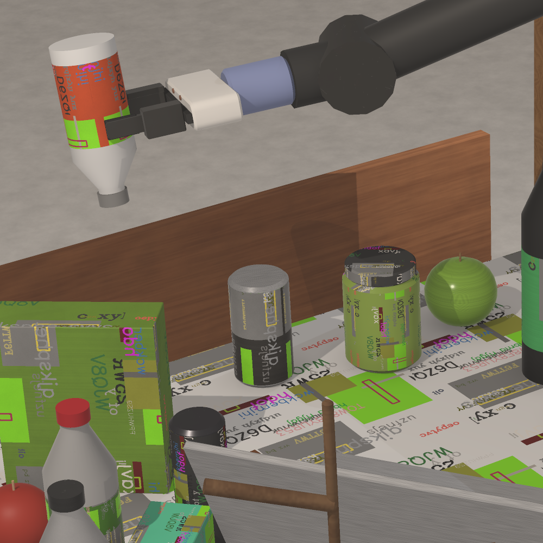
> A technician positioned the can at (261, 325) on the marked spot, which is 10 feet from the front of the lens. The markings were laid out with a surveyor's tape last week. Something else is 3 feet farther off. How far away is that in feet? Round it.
13
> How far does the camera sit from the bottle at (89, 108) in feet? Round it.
9
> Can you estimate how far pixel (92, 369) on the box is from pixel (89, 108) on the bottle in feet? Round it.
1
